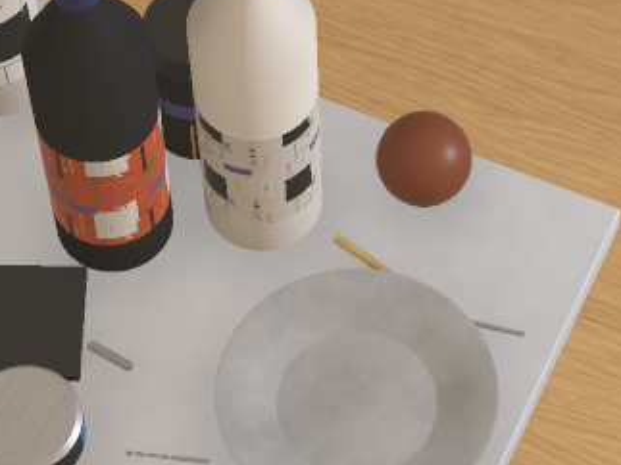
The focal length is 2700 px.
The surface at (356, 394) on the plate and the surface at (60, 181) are 0.9 feet apart.
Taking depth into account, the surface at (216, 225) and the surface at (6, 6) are 0.7 feet apart.
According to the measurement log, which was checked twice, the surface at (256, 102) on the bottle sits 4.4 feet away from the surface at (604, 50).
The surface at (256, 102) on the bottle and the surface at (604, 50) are 4.4 feet apart.
